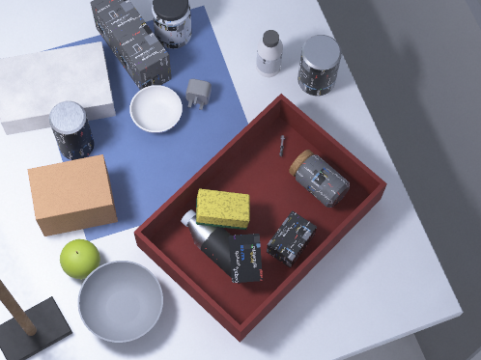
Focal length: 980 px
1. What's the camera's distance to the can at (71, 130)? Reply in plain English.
Depth: 172 centimeters.
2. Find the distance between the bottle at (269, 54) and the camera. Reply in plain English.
It's about 182 centimeters away.
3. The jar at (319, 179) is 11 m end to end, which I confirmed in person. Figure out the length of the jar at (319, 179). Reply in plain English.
11 m can't be right. It looks like about 11 centimeters.
